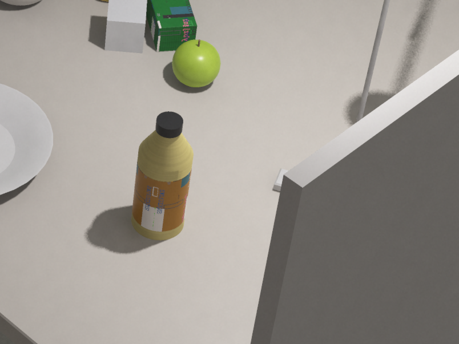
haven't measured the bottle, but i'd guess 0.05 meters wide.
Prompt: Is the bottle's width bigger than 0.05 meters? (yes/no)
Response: Yes

